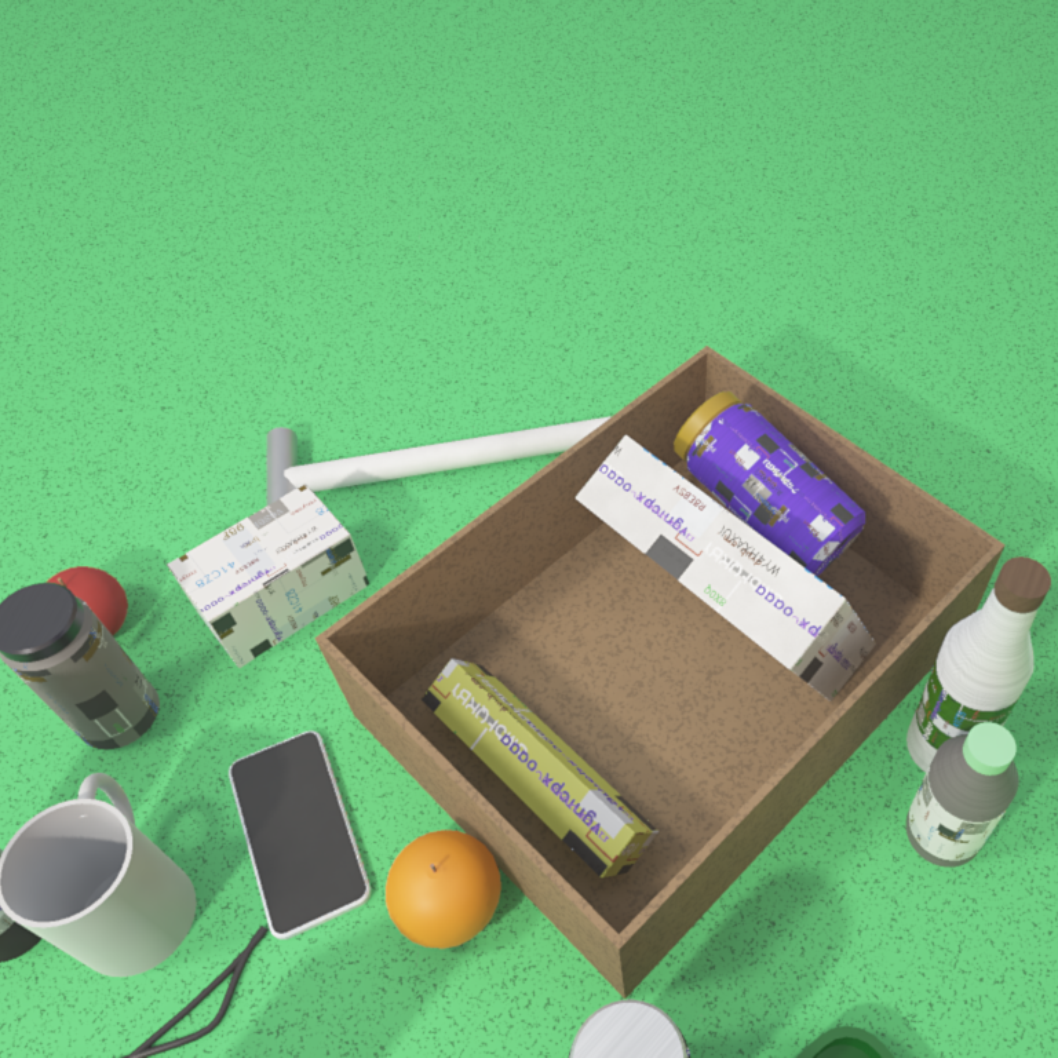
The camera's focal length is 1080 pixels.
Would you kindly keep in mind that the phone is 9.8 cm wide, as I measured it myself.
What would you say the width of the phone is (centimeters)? 9.8 cm.
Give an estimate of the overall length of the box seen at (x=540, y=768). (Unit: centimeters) 27.4 cm.
